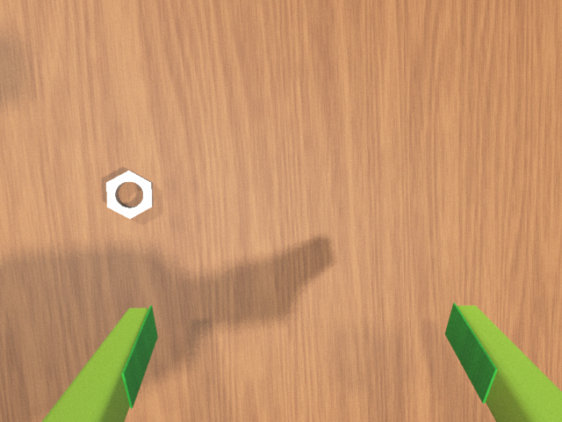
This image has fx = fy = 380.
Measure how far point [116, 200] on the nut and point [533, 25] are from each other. 21.9 centimetres
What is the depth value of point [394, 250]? 18.8 centimetres
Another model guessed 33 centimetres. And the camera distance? 18.8 centimetres
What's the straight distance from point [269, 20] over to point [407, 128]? 8.1 centimetres
